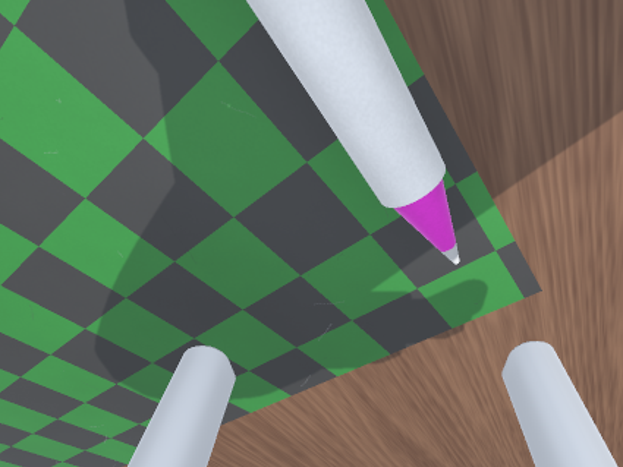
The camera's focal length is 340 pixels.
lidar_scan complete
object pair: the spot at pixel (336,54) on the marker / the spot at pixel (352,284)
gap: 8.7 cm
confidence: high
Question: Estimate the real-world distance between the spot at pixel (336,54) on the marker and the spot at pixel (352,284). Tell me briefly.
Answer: I get 8.7 cm.

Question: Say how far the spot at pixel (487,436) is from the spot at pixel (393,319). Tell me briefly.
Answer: I get 14.9 cm.

